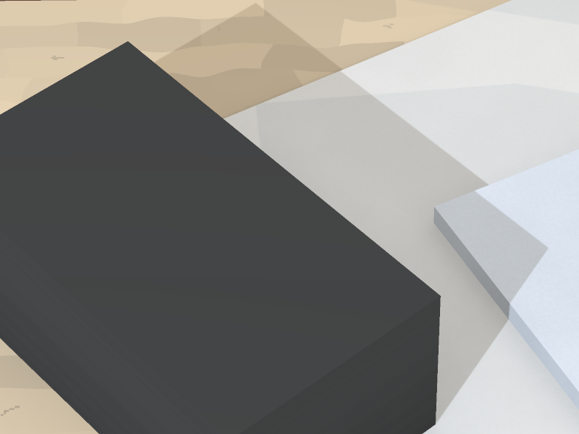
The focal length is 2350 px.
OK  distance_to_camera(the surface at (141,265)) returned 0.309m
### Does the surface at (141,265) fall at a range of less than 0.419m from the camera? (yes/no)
yes

